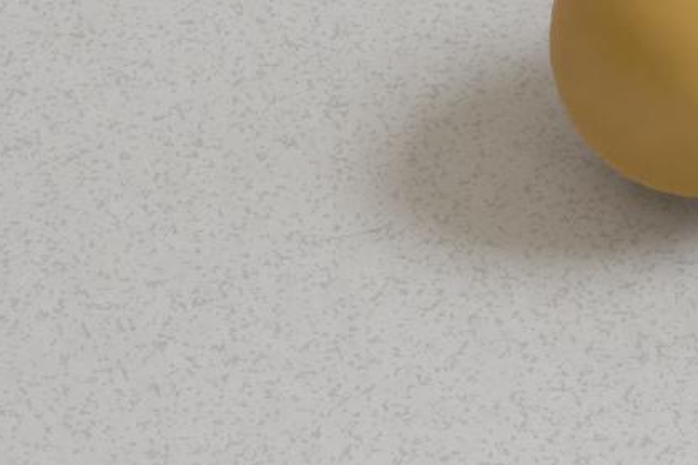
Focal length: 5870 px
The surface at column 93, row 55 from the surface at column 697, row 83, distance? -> ~0.5 ft
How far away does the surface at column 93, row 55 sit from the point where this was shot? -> Depth: 4.4 ft.
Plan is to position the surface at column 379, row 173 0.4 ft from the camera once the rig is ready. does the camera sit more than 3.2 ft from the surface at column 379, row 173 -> Yes.
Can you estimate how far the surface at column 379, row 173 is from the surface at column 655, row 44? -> 0.3 ft
